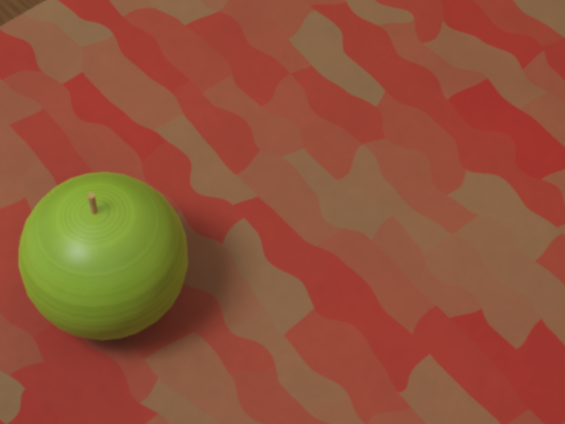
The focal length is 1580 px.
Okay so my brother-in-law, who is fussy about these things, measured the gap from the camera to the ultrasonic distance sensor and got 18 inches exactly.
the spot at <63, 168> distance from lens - 25.8 inches.
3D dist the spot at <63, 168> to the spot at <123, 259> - 4 inches.
